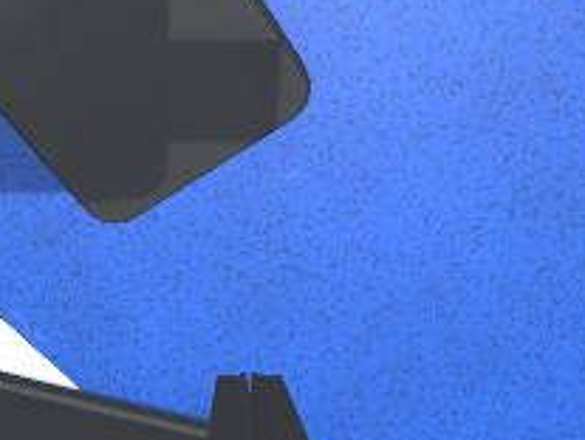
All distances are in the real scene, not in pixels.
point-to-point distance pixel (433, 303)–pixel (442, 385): 3.6 cm.
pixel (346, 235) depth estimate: 28.6 cm.
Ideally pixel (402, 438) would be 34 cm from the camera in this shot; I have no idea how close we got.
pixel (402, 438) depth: 33.4 cm.
